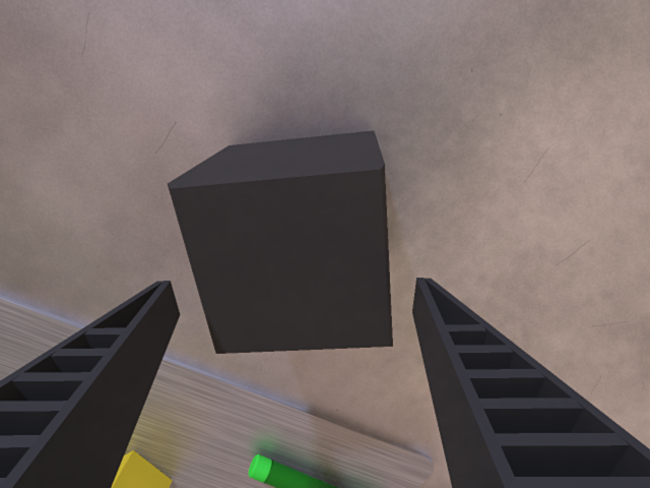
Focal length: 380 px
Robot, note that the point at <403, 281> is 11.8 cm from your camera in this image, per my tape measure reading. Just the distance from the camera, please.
11.8 cm.
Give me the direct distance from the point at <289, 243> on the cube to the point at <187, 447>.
Approx. 12.7 cm.
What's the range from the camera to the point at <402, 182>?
Approx. 10.5 cm.
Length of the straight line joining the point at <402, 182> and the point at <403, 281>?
Approx. 3.1 cm.
